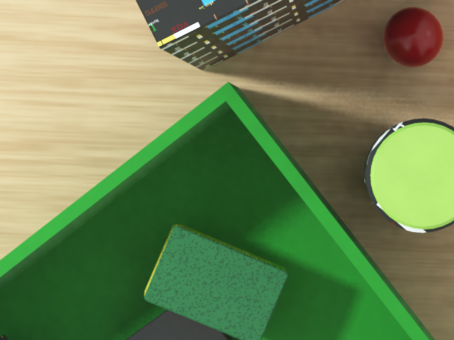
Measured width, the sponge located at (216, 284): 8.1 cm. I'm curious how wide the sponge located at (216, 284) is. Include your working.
Physical size = 8.1 cm (your figure)
There's nothing to calculate: the width is 8.1 cm.
